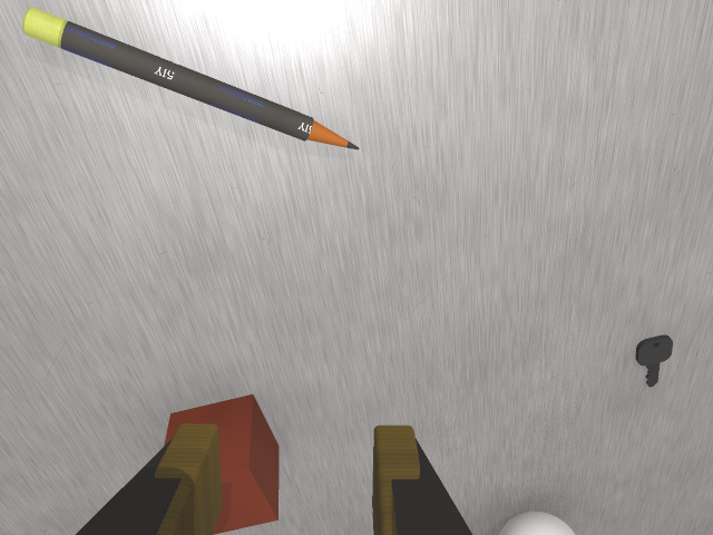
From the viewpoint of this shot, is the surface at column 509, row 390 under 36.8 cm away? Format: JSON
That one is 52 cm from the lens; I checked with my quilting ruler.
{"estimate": false}
